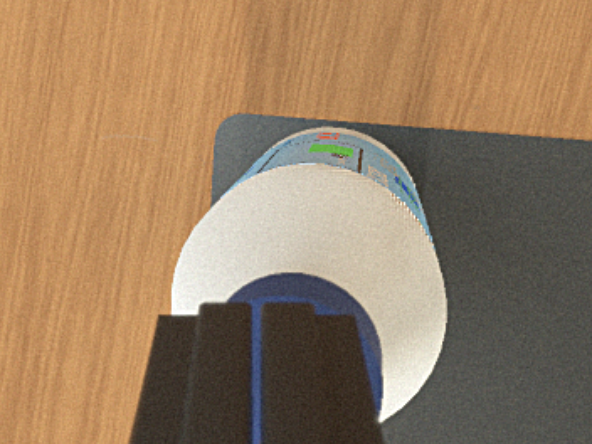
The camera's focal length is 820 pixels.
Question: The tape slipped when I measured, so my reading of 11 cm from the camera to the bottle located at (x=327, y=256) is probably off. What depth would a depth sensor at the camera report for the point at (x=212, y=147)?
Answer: 25 cm

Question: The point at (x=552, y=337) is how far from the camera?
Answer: 25 cm

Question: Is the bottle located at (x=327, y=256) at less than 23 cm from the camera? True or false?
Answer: true

